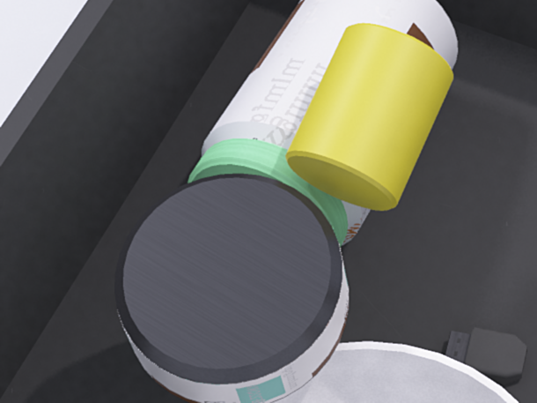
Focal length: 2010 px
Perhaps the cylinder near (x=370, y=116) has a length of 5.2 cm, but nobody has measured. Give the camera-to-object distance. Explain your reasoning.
Real span ≈ 7.1 cm
Edge pixels: (333, 196), (409, 35)
Apparent span = √((409 - 333)² + (196 - 35)²) = 178 px
Distance = focal length · real span / apparent span = 2010 · 7.1 / 178 = 80.2 cm
